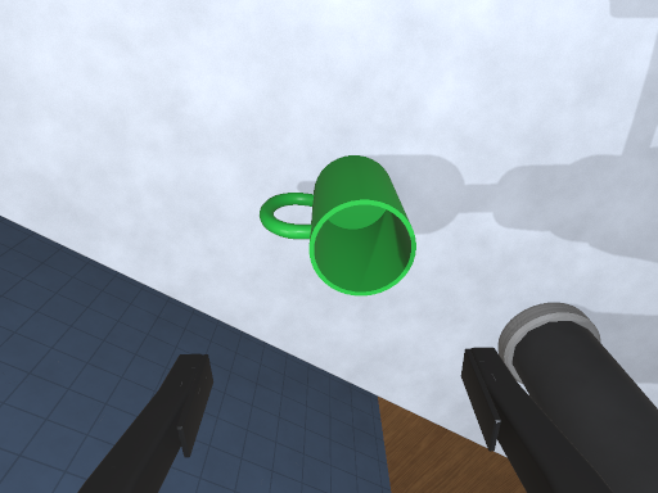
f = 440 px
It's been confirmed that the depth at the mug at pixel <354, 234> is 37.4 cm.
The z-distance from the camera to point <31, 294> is 77.1 cm.
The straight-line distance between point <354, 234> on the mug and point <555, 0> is 22.5 cm.
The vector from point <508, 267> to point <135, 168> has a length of 33.9 cm.
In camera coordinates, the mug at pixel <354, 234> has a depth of 37.4 cm.
